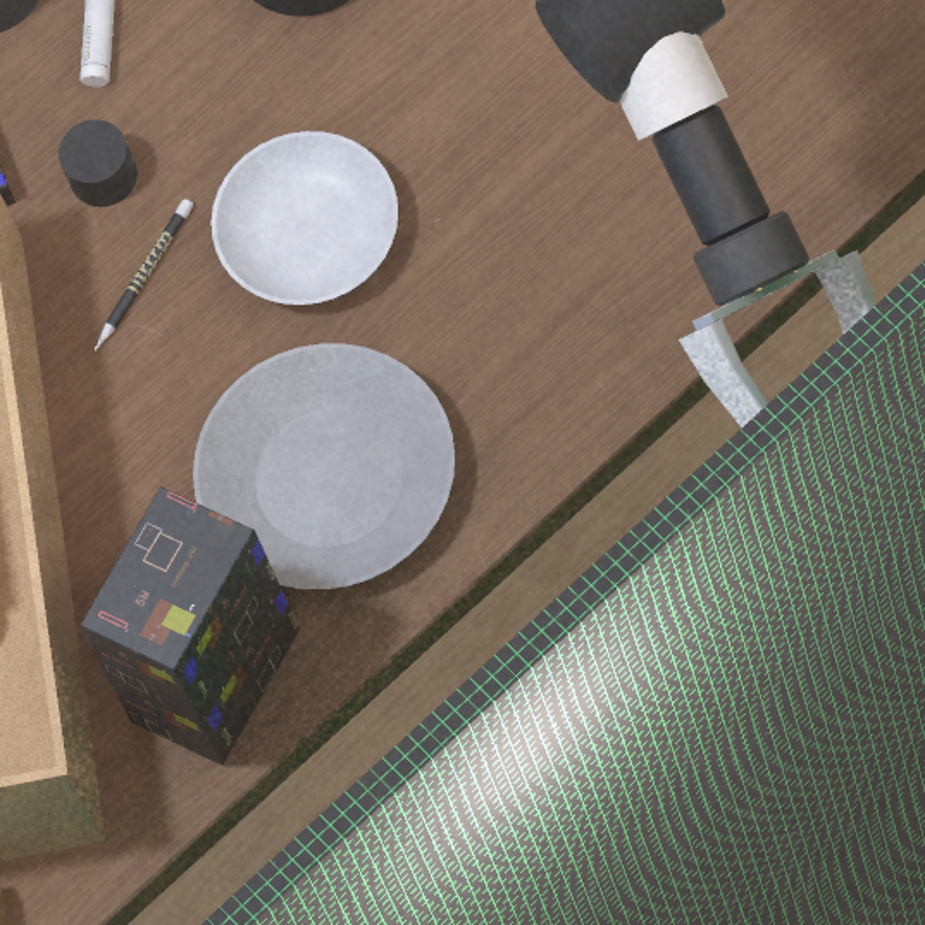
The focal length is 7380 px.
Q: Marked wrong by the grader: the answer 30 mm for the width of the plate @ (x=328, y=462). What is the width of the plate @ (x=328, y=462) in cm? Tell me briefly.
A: Around 15 cm, I'd say.
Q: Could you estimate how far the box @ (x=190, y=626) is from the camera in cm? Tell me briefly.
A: Roughly 426 cm from the viewpoint.
